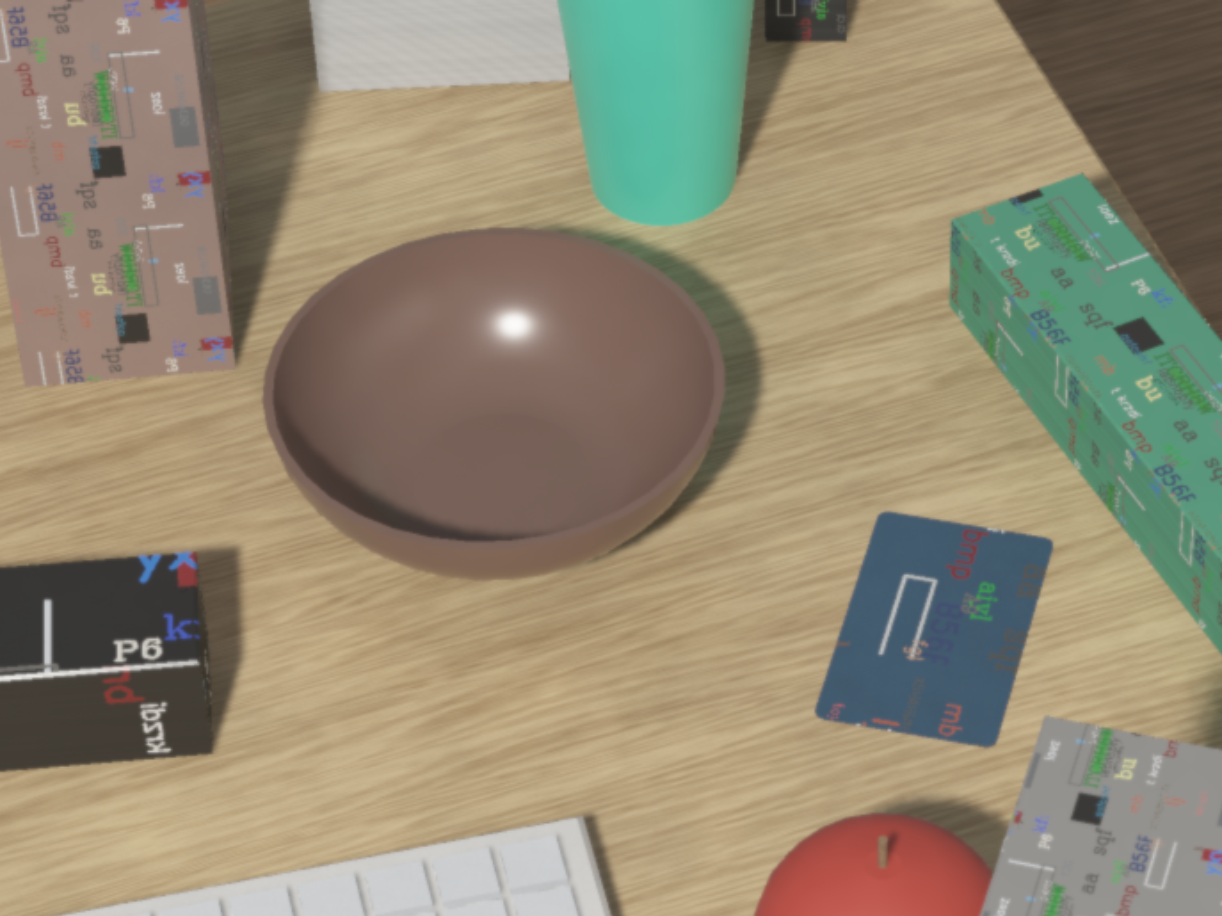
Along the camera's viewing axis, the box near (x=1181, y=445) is 1.46 m out.
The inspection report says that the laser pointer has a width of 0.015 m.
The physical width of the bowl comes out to 0.14 m.
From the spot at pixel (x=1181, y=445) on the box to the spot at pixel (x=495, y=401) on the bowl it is 0.22 m.
